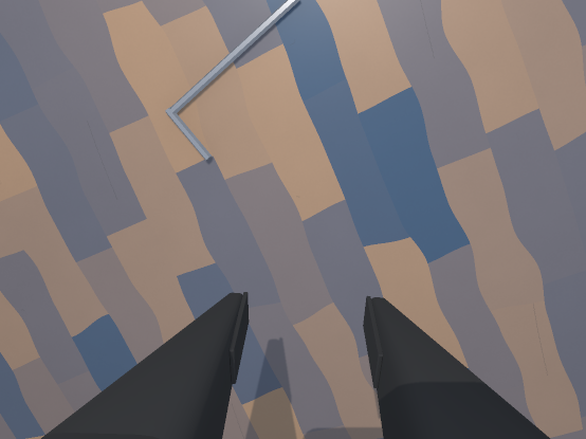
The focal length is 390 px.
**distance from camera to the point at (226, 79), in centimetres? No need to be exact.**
17 centimeters

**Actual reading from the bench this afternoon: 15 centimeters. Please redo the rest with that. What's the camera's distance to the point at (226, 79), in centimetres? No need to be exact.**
15 centimeters

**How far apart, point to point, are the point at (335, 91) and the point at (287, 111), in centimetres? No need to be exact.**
2 centimeters

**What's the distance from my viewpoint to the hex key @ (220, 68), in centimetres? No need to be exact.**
15 centimeters

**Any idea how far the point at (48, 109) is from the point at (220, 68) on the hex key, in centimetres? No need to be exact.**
7 centimeters

